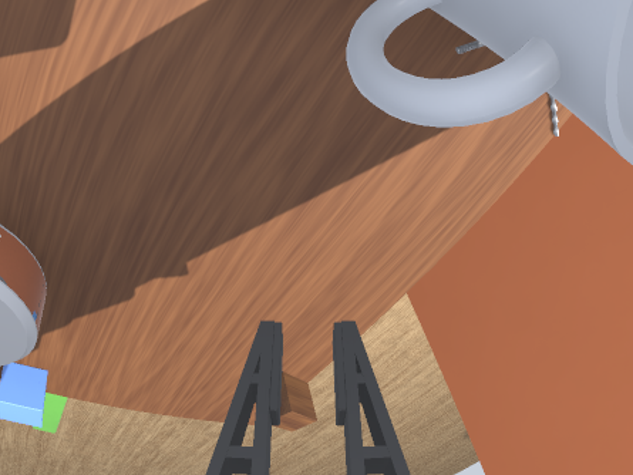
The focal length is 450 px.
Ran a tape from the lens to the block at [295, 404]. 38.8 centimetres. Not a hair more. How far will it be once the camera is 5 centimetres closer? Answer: 33.8 centimetres.
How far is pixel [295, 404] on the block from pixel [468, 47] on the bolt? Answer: Roughly 32.3 centimetres.
